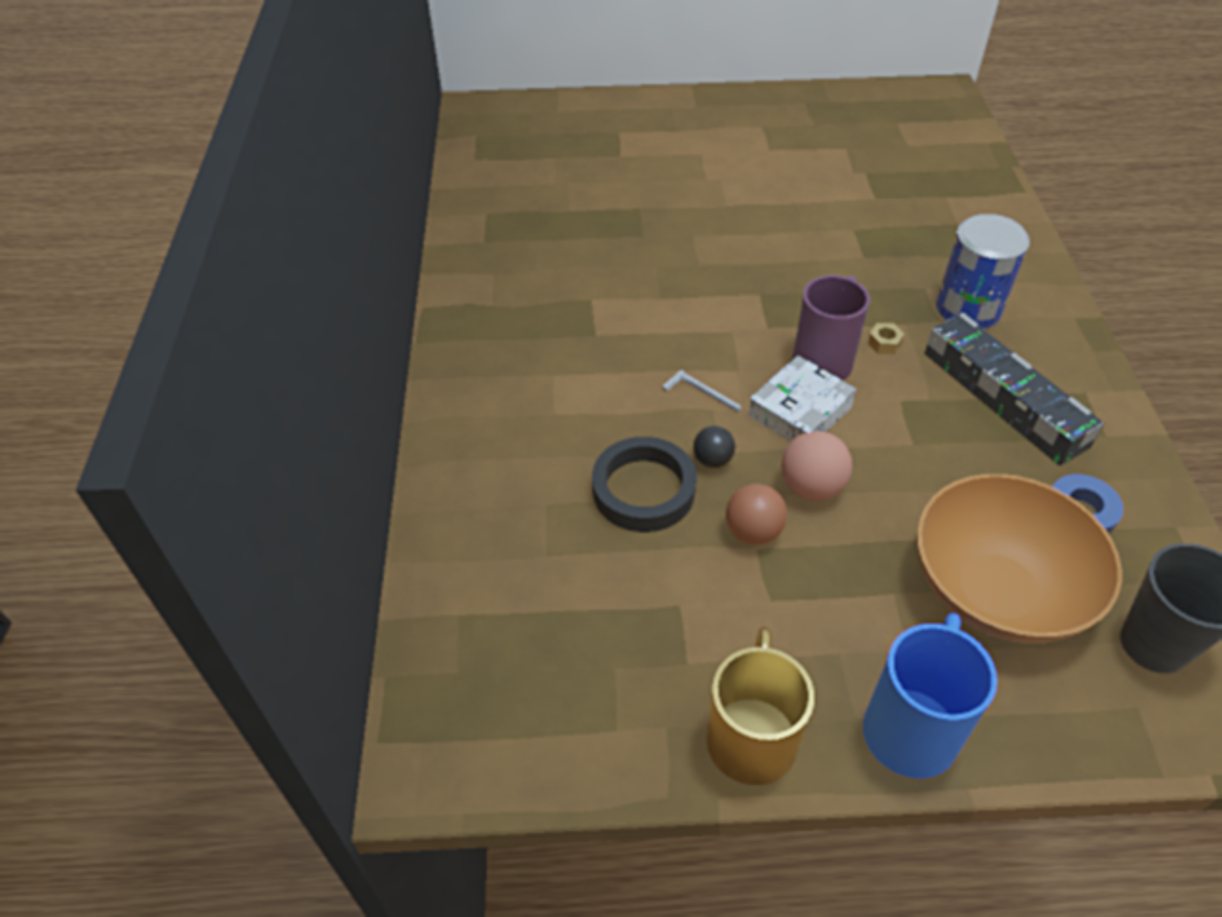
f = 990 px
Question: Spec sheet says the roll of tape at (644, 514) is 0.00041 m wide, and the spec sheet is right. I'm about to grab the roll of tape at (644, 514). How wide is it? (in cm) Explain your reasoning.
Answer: 0.00041 m can't be right, so I'll go by the picture.
Depth ≈ 95.4 cm
Edges: (592, 484), (695, 484)
Apparent size = 695 − 592 = 103 px
True size = depth × apparent size ÷ focal length = 95.4 × 103 ÷ 990 = 9.9 cm
